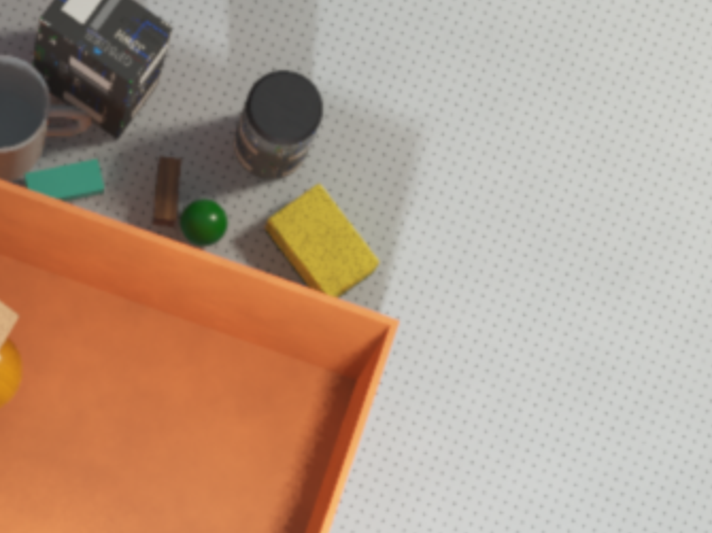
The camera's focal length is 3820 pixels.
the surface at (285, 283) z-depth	3.07 meters
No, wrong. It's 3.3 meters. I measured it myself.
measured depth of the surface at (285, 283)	3.3 meters
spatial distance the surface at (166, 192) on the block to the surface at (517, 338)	0.35 meters
